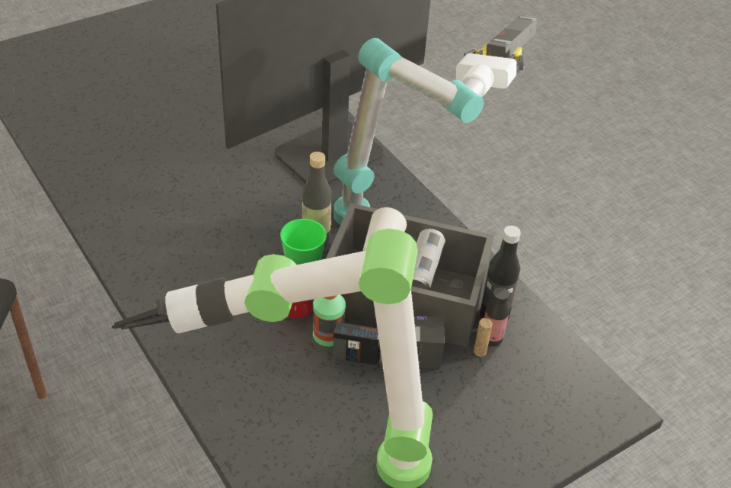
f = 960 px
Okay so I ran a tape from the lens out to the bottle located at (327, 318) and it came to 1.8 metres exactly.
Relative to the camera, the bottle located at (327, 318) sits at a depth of 1.8 metres.
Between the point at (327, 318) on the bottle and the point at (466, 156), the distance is 2 metres.
